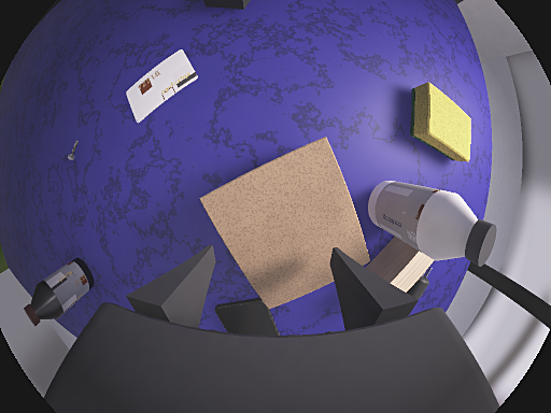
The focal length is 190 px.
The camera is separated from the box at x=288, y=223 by 117 mm.
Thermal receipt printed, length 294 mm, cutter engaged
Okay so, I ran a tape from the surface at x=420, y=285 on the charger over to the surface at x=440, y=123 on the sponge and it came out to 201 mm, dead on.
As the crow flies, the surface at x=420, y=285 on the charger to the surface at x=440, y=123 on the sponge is 201 mm.
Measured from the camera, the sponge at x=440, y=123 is 136 mm away.
